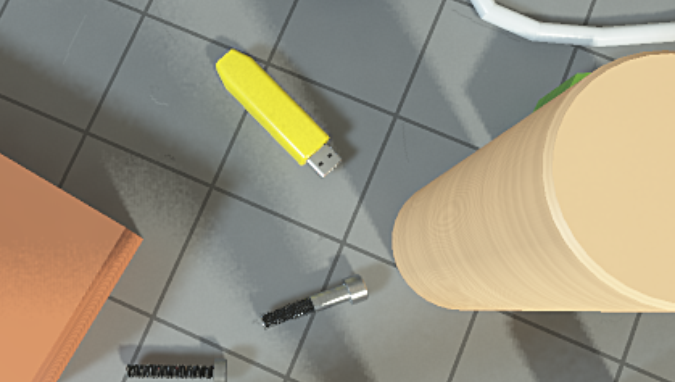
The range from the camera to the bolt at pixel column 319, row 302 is 16.1 centimeters.
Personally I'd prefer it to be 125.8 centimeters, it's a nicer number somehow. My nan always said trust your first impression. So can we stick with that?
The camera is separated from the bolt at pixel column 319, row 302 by 16.1 centimeters.
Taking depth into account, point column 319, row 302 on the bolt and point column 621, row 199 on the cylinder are 8.9 centimeters apart.
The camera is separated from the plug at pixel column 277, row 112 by 16.8 centimeters.
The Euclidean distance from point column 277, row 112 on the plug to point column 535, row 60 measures 8 centimeters.
